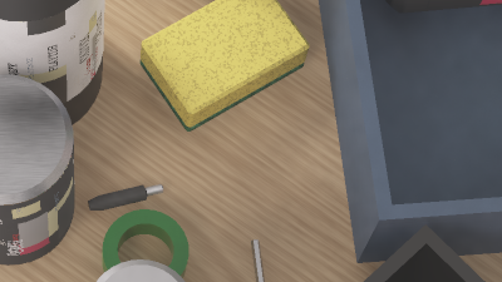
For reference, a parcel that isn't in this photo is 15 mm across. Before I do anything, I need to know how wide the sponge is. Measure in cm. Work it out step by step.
Depth: about 95.3 cm
Endpoints: (199, 11), (249, 96)
Apparent span = sqrt((249 - 199)^2 + (96 - 11)^2) = 99 px
Focal length: about 1600 px
True span = depth * apparent span / focal length = 95.3 * 99 / 1600 = 5.9 cm
